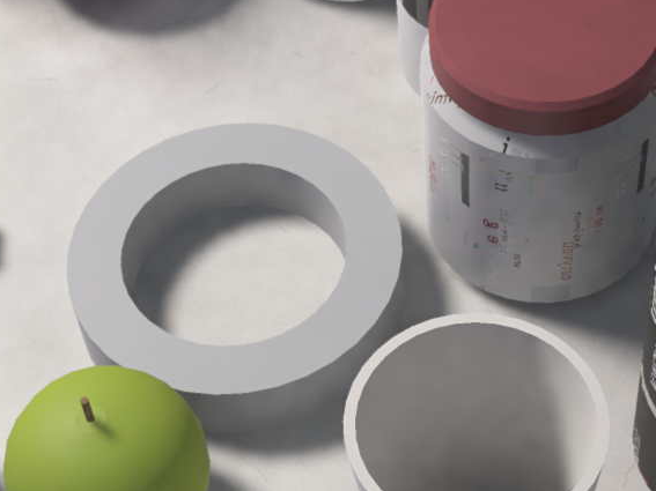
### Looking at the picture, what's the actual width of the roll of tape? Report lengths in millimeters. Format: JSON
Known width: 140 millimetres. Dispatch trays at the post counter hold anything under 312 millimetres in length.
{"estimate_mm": 140}

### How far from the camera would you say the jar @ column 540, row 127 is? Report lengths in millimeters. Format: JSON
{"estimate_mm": 667}

